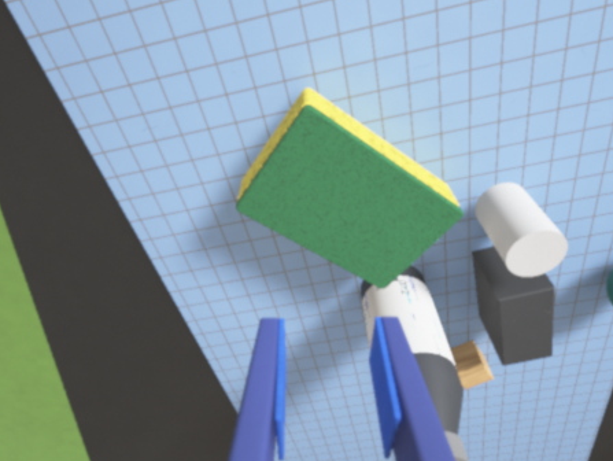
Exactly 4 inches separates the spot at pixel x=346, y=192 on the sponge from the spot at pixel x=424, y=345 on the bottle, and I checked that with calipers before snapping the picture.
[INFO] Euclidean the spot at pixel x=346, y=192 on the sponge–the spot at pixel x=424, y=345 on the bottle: 4 inches
